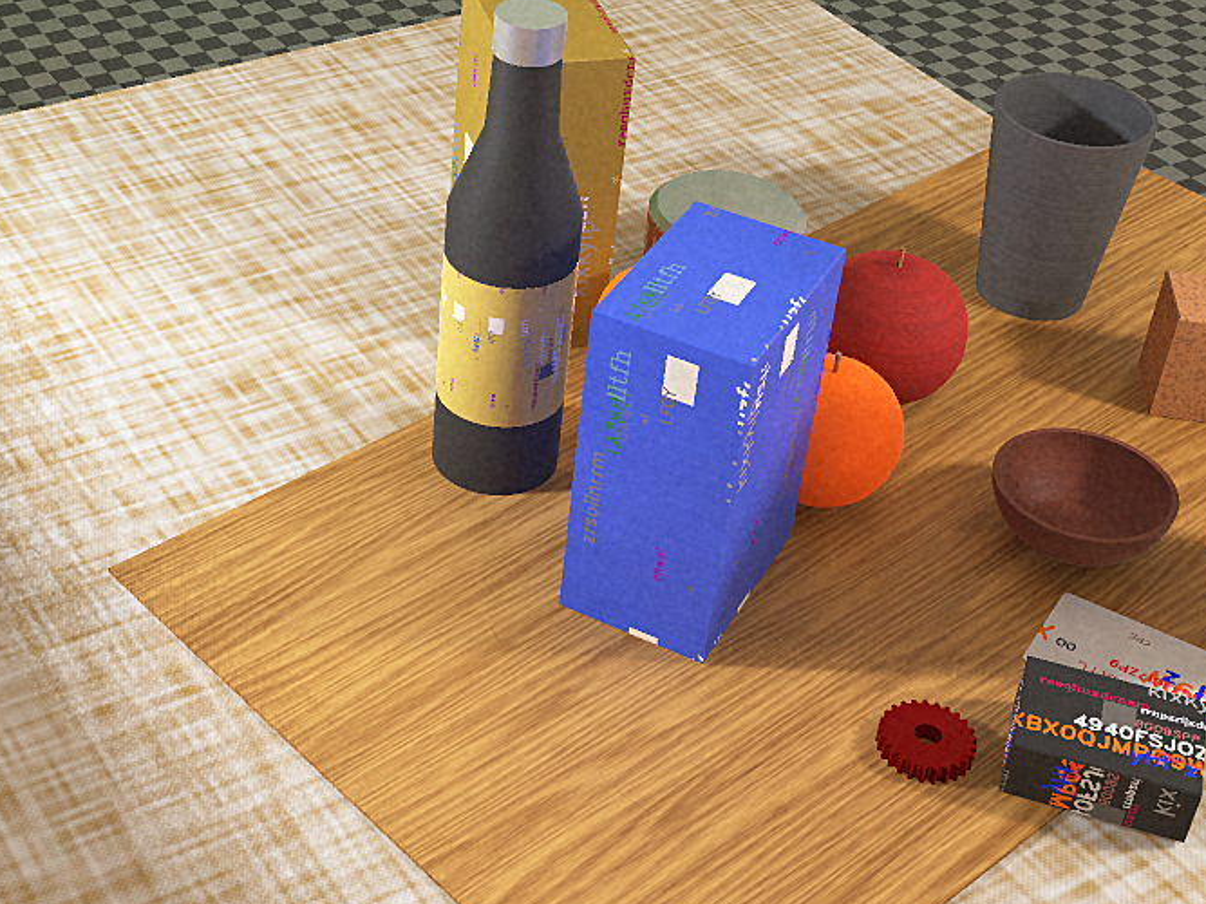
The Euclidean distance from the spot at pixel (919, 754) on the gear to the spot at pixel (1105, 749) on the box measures 71 millimetres.
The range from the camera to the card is 889 millimetres.
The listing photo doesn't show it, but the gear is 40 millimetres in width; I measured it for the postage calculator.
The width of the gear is 40 millimetres.
